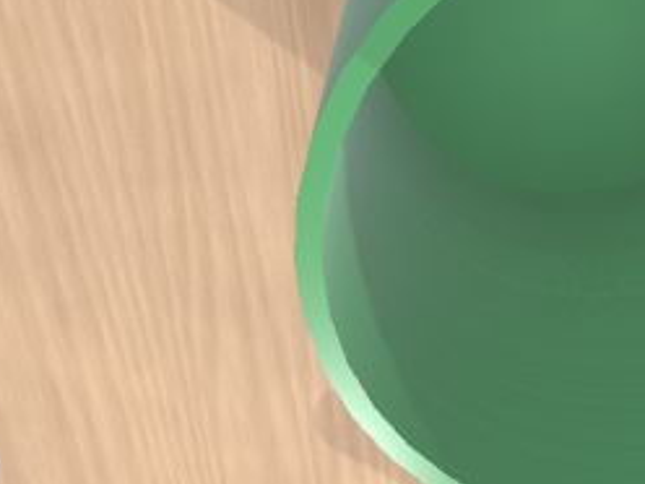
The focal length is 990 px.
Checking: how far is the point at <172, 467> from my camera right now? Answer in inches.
10
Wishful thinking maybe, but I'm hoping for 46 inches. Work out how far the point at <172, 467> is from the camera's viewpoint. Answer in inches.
10
